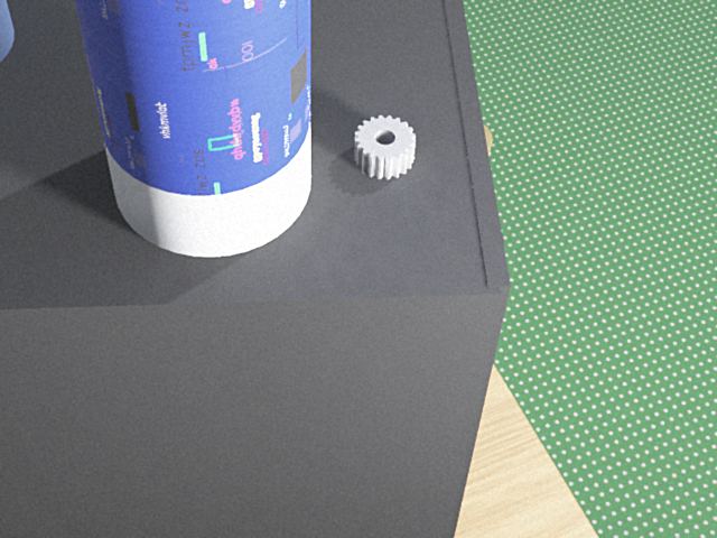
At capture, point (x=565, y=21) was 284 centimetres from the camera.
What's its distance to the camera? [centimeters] 284
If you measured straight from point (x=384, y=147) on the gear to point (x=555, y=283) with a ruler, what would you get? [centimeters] 186
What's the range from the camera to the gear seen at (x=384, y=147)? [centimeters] 56
